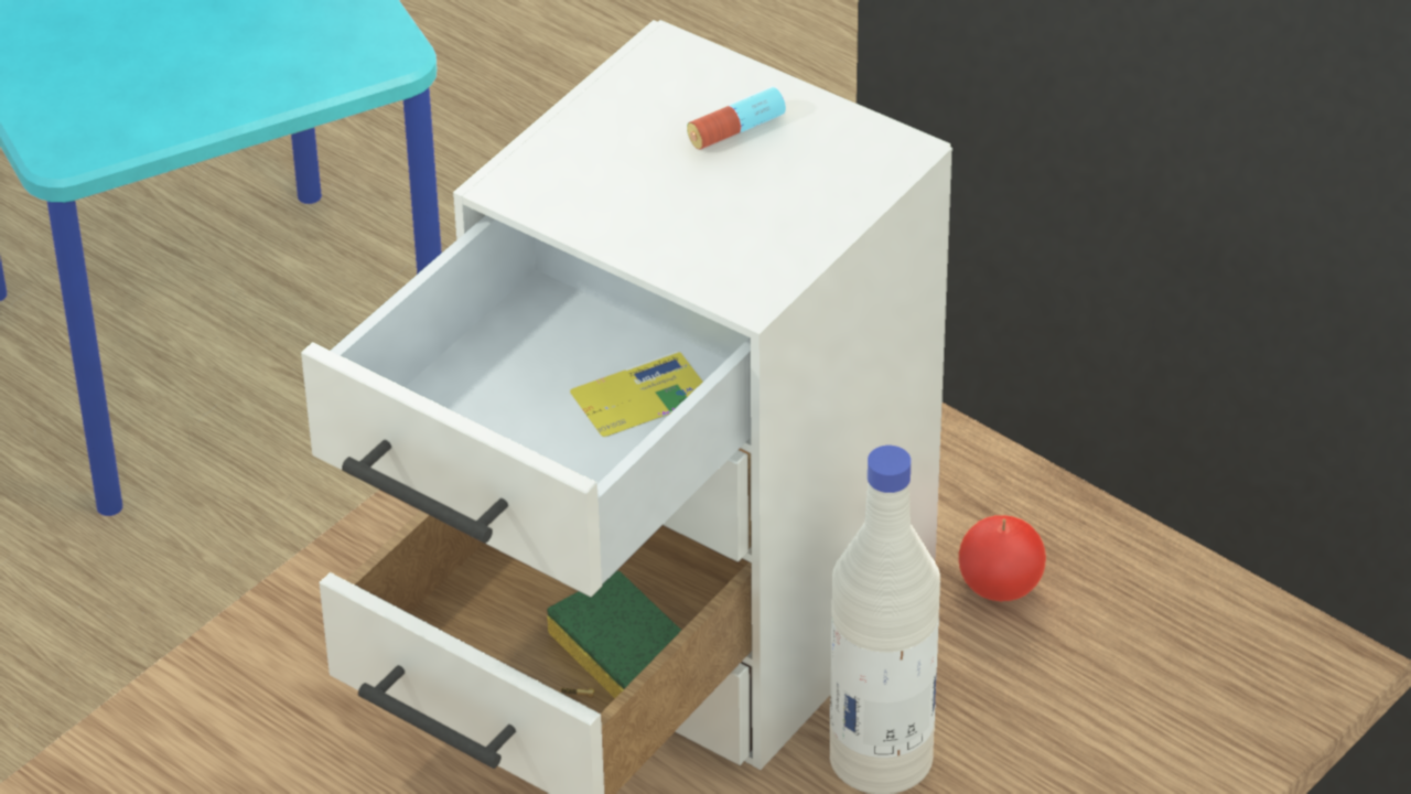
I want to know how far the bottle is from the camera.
2.79m
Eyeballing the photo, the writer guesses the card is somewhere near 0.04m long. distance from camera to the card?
2.73m
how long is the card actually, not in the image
0.08m
